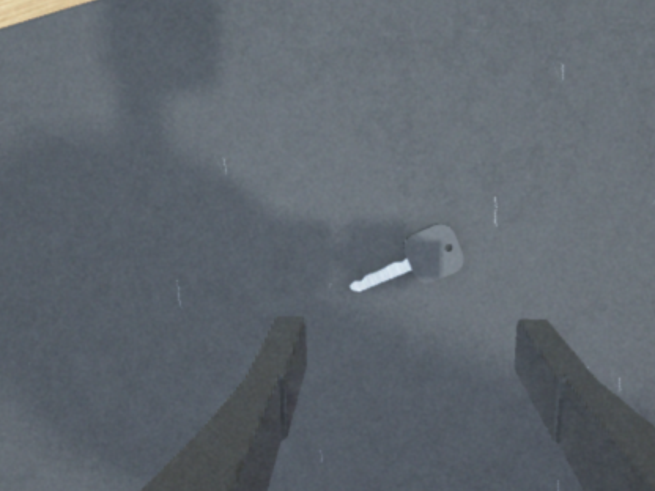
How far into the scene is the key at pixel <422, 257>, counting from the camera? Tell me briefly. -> Roughly 261 millimetres from the viewpoint.
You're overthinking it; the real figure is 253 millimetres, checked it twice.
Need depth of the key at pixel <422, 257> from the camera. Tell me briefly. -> Depth: 253 millimetres.
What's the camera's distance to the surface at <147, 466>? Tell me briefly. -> 298 millimetres.
